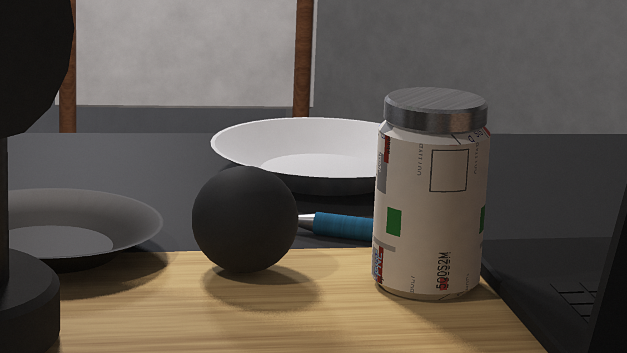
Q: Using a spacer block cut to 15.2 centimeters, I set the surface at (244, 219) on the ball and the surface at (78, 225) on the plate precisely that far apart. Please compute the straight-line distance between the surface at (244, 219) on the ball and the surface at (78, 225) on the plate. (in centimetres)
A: 15.2 cm
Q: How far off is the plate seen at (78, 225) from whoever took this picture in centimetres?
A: ~103.8 cm
